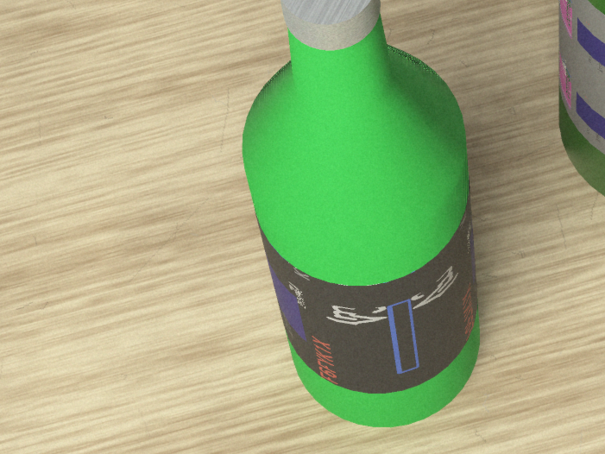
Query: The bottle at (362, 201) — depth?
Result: About 894 millimetres
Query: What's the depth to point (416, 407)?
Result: About 1063 millimetres
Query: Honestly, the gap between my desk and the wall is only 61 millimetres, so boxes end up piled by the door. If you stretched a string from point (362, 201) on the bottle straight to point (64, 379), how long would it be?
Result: About 244 millimetres
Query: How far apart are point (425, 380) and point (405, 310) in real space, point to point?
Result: About 78 millimetres
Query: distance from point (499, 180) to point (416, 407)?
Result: About 110 millimetres
